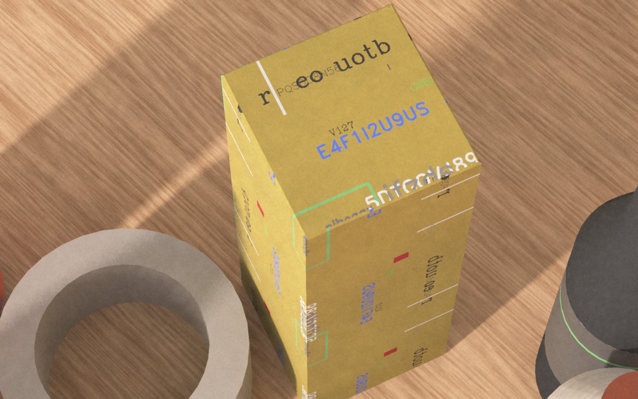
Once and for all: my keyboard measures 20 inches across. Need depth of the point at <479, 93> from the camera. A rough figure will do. roughly 36 inches
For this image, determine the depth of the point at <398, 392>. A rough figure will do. roughly 34 inches
